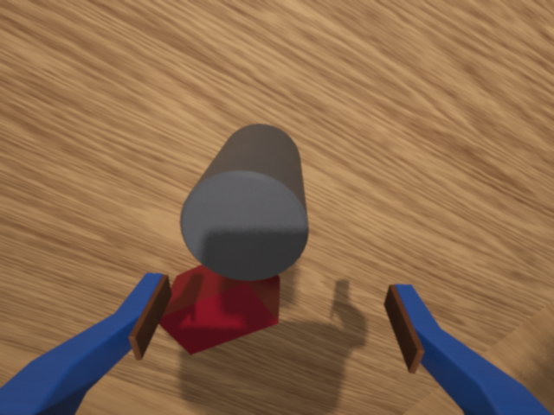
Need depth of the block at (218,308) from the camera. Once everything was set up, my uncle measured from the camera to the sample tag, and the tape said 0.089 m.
0.161 m.
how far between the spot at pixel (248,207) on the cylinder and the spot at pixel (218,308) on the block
0.091 m.
